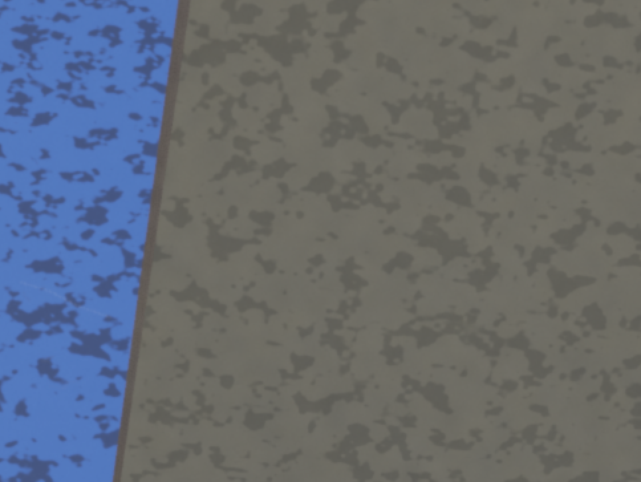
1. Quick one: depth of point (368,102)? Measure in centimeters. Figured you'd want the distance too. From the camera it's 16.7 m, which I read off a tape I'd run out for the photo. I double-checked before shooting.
Roughly 16.7 cm. The 16.7 m figure must have the wrong number or unit.
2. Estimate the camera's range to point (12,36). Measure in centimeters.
42.3 cm
